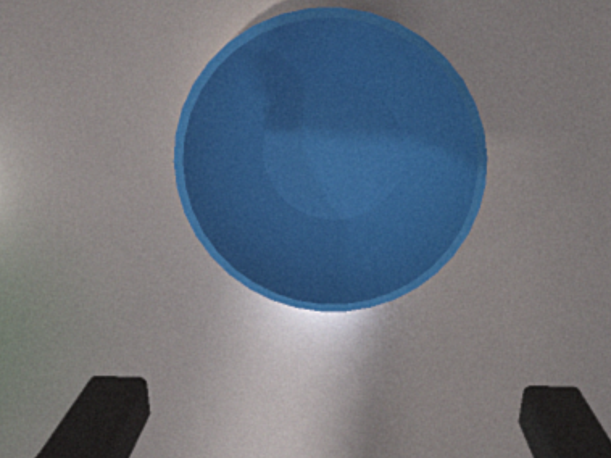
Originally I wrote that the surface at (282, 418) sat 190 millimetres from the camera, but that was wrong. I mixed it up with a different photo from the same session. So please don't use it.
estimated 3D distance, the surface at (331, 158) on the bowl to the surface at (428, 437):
137 millimetres
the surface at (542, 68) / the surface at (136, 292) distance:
183 millimetres
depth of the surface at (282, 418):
256 millimetres
